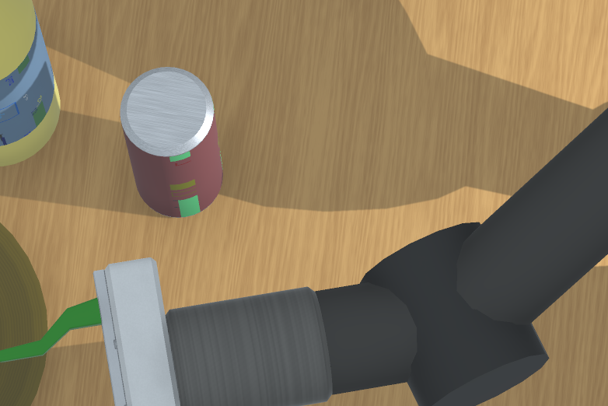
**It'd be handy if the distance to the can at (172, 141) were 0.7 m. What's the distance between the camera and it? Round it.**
approximately 1.8 m

